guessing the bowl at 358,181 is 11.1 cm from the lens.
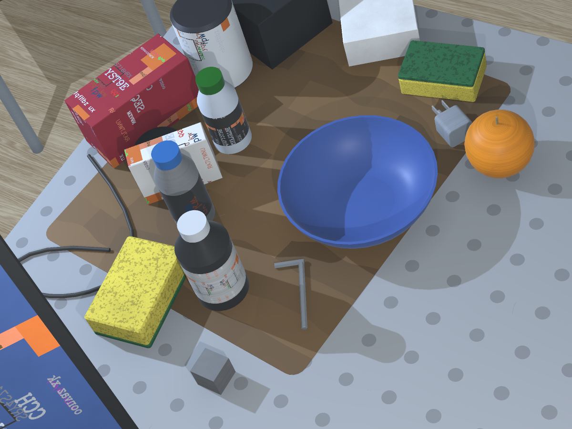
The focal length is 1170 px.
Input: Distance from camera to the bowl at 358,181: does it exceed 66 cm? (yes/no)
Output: Yes
